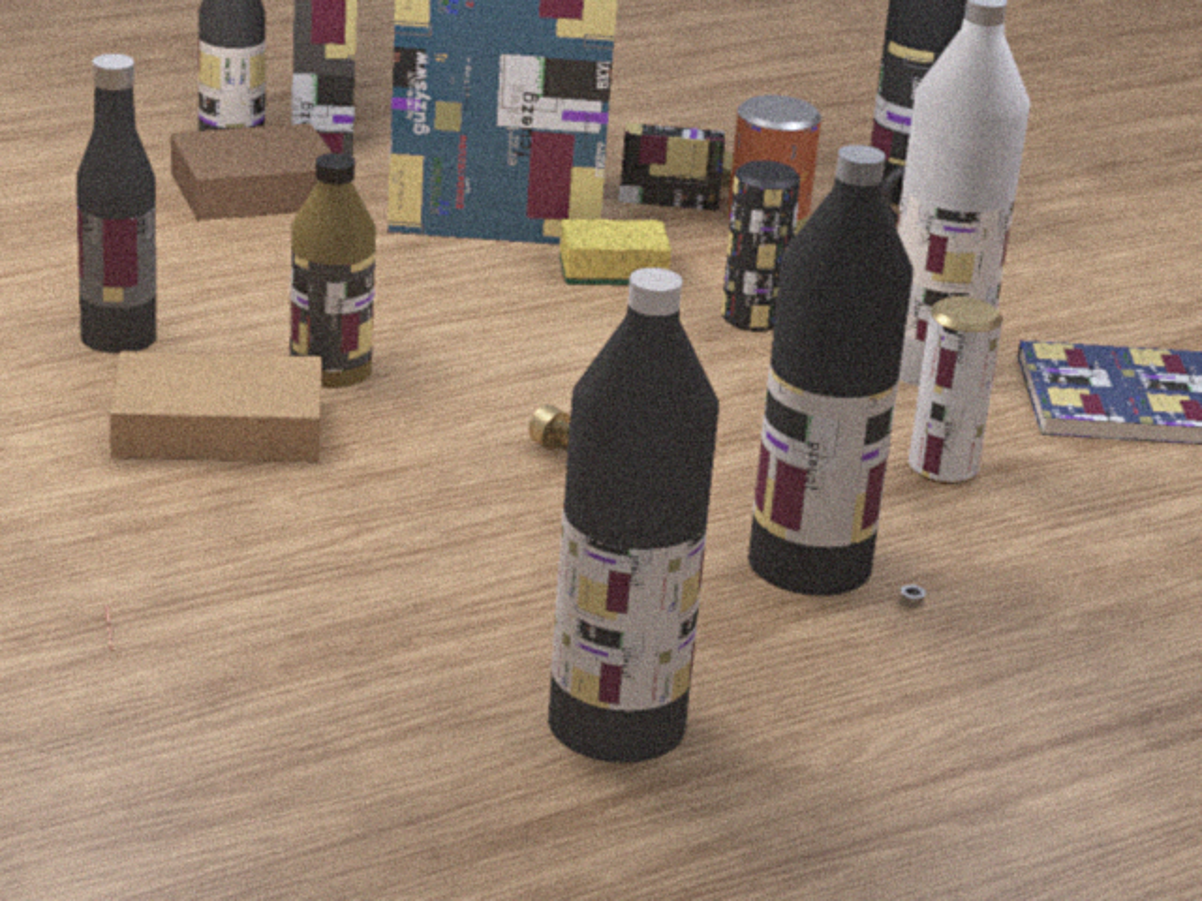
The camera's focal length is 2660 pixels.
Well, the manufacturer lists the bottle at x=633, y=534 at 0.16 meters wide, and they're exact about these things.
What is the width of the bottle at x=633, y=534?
0.16 meters

